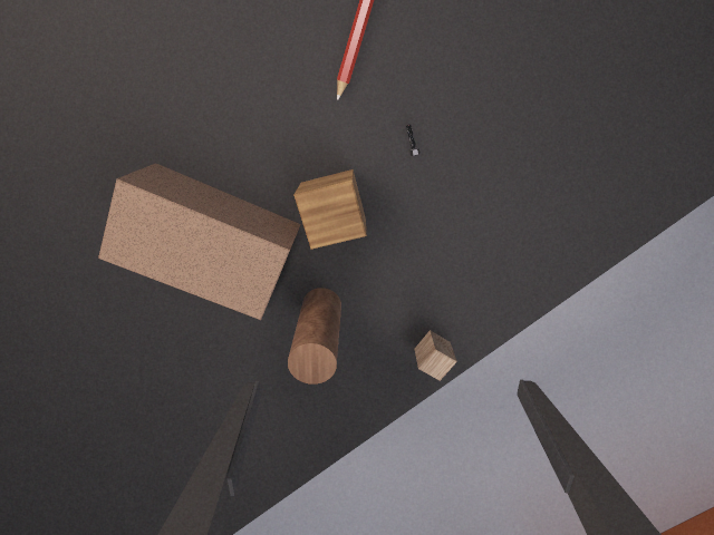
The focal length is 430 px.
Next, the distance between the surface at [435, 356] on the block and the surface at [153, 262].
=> 0.229 m
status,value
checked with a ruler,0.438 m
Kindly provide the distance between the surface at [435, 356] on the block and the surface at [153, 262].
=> 0.438 m
